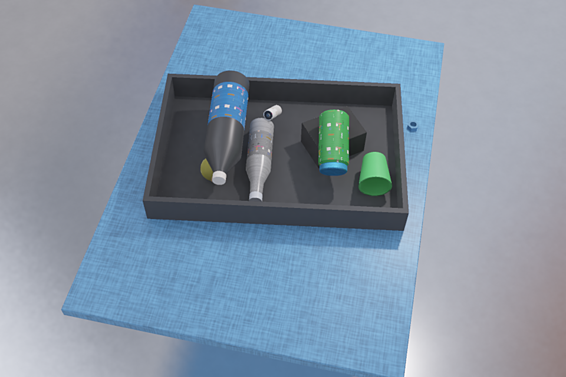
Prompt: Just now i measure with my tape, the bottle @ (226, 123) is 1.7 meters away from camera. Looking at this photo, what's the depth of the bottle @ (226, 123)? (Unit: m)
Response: 1.7 meters.

